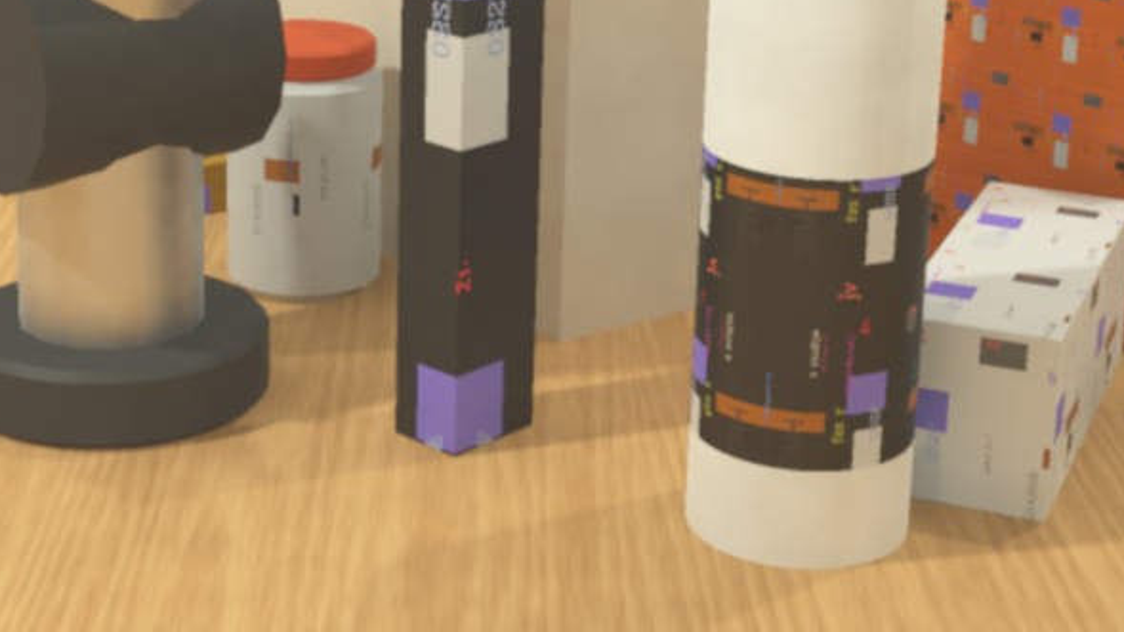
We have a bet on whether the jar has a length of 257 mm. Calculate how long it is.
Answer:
138 mm
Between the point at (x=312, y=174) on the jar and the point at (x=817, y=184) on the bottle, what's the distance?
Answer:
348 mm
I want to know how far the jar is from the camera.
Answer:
1152 mm
